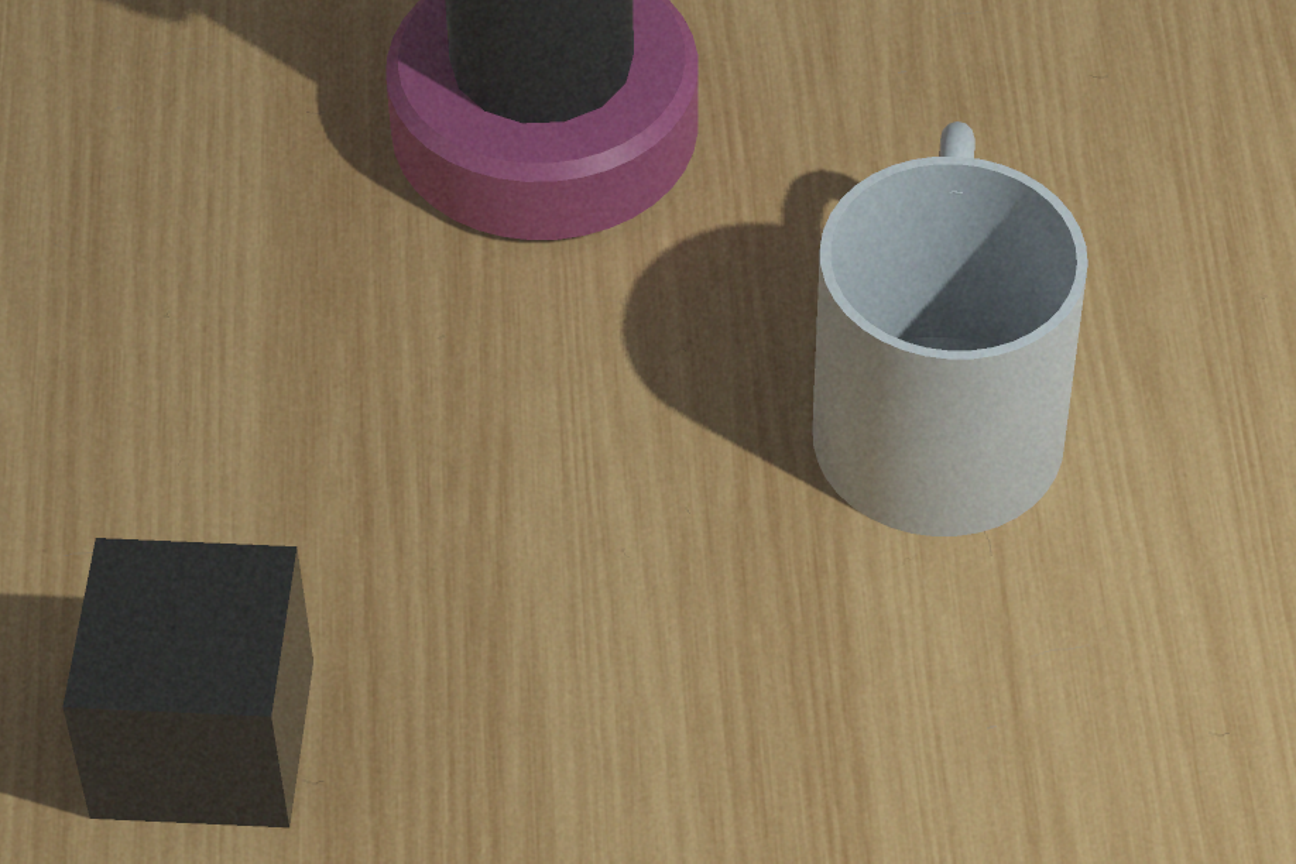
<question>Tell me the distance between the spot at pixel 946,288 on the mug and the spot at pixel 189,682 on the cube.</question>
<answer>~10.4in.</answer>
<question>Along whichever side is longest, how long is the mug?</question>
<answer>~4.7in.</answer>
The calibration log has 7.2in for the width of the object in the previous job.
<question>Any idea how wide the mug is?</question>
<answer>~2.9in.</answer>
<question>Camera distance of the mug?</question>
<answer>~42.5in.</answer>
